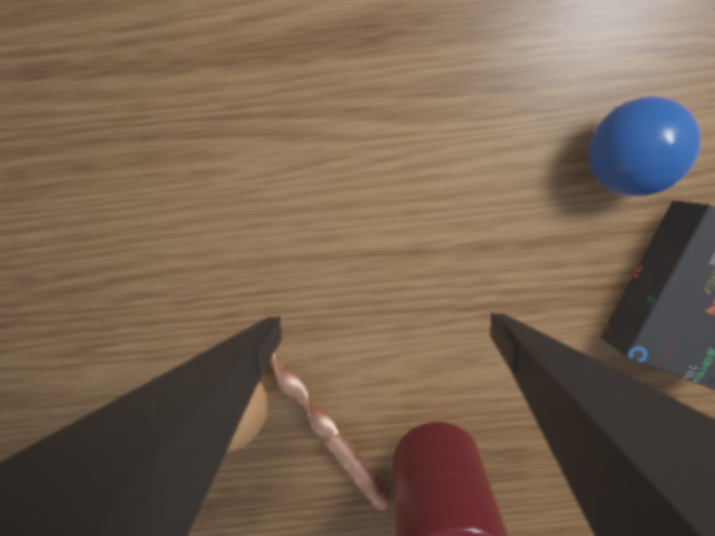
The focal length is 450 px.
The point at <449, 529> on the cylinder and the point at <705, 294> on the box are 0.157 m apart.
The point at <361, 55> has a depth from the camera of 0.211 m.
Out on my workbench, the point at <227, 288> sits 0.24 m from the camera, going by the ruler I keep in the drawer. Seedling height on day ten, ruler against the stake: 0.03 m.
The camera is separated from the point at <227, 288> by 0.24 m.
